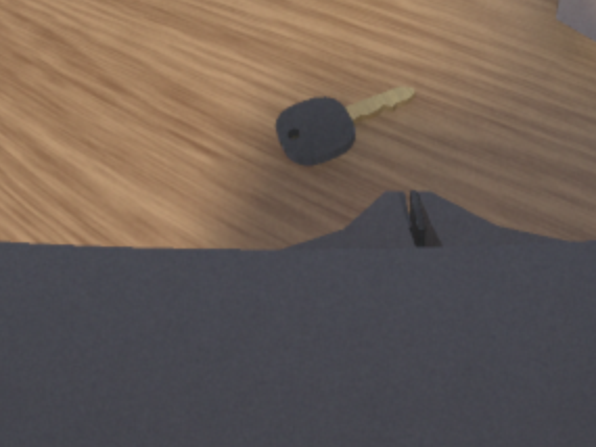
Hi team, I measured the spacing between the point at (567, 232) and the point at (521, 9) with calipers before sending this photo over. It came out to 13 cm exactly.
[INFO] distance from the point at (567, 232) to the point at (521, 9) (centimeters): 13
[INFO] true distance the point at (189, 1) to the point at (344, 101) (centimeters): 12
